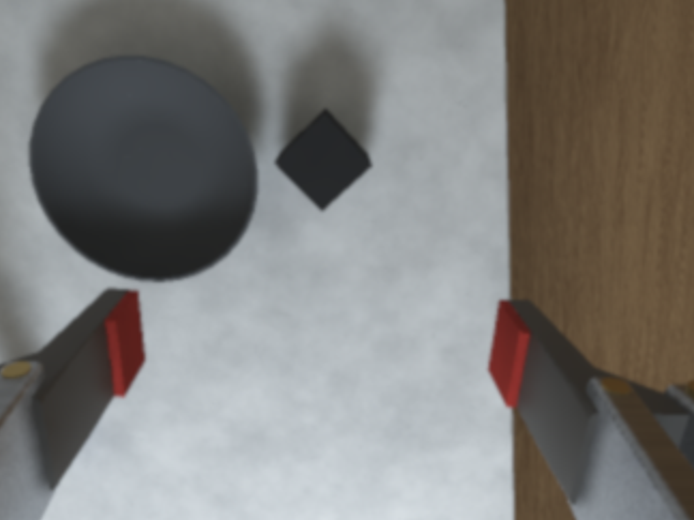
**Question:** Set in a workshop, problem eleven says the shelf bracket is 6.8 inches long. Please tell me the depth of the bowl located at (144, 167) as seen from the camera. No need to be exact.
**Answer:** The depth of the bowl located at (144, 167) is 16 inches.

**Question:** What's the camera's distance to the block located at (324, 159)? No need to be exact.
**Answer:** The z-distance from the camera to the block located at (324, 159) is 15 inches.

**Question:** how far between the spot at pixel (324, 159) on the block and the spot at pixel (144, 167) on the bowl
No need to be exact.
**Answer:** The 3D distance between the spot at pixel (324, 159) on the block and the spot at pixel (144, 167) on the bowl comes to 6 inches.

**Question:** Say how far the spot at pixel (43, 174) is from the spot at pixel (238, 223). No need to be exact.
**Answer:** The spot at pixel (43, 174) and the spot at pixel (238, 223) are 6 inches apart.

